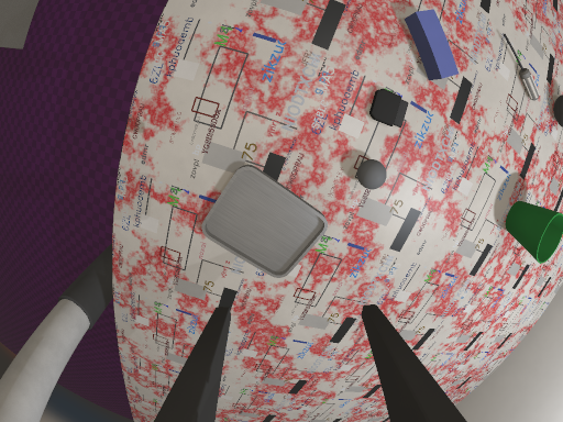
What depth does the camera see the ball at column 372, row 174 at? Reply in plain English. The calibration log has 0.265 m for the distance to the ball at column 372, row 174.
Seen from the camera, the ball at column 372, row 174 lies at a depth of 0.265 m.
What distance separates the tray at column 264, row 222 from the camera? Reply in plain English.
The range from the camera to the tray at column 264, row 222 is 0.314 m.
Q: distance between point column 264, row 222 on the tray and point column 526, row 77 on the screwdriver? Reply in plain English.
In the real scene, point column 264, row 222 on the tray and point column 526, row 77 on the screwdriver are separated by 0.467 m, point to point.
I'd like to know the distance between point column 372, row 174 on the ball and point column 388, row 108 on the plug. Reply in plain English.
Straight-line distance, point column 372, row 174 on the ball to point column 388, row 108 on the plug: 0.081 m.
